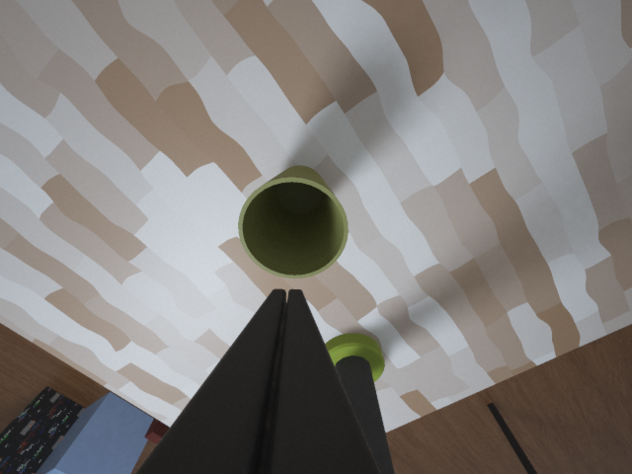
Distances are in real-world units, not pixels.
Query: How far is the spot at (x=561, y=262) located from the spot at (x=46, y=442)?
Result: roughly 2512 mm
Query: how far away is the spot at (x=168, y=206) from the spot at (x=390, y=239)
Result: roughly 247 mm
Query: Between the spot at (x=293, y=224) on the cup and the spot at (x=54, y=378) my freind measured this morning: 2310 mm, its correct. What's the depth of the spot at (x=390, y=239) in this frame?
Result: roughly 310 mm
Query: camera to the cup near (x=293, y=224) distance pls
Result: roughly 268 mm
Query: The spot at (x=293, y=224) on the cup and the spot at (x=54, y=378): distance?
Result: 2310 mm
